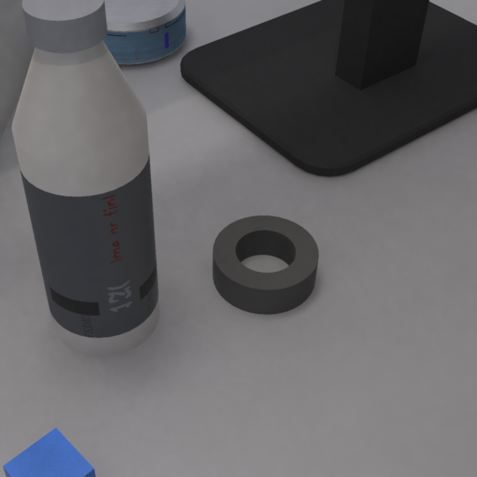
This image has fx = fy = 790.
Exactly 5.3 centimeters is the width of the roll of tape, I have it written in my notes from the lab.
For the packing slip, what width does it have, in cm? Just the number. 5.3
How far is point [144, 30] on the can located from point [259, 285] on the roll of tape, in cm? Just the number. 24.5
